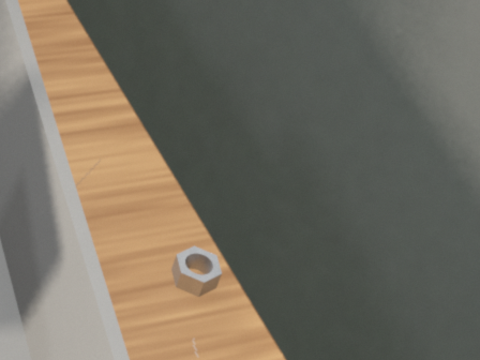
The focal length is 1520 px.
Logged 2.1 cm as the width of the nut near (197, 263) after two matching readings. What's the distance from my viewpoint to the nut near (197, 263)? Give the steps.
Real span = 2.1 cm (your figure)
Edges: (173, 261), (217, 280)
Span in pixels = √((217 − 173)² + (280 − 261)²) = 48 px
Distance = focal length × real span ÷ span in pixels = 1520 × 2.1 ÷ 48 = 66.5 cm
